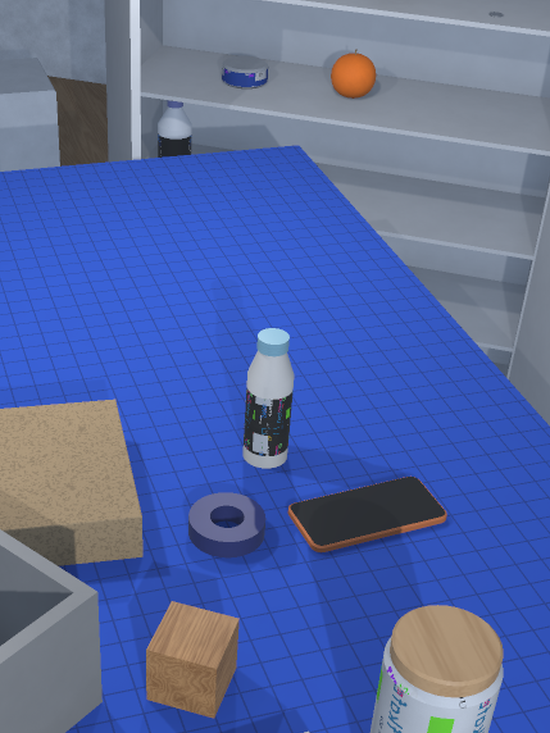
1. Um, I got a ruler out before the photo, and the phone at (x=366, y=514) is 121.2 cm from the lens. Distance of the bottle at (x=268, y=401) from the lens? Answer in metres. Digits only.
1.234
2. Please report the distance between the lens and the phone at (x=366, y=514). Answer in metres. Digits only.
1.212
